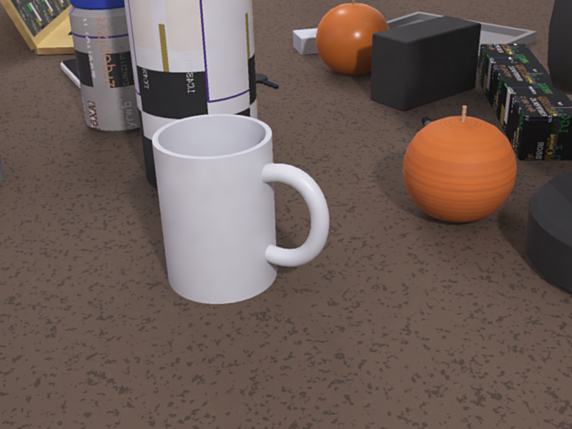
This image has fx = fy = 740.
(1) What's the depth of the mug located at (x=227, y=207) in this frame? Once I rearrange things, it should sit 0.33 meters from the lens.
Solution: about 0.392 meters
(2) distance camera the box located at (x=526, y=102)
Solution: about 0.591 meters
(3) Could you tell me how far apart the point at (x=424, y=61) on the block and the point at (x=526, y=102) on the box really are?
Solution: about 0.119 meters
